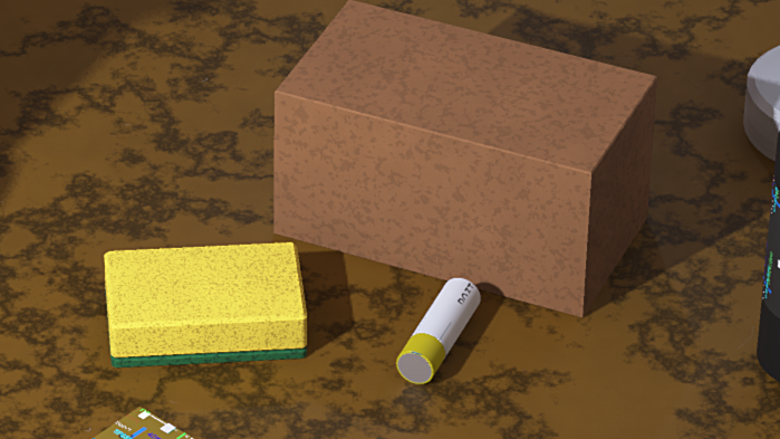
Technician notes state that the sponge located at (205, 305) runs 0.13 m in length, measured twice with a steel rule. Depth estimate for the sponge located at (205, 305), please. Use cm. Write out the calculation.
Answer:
Physical span ≈ 13.0 cm, as given
Opposite edges: (107, 309), (303, 300)
Apparent span = sqrt((303 - 107)^2 + (309 - 300)^2) = 196 px
Focal length ≈ 3920 px
Distance = focal length * physical span / apparent span = 3920 * 13.0 / 196 = 260.0 cm
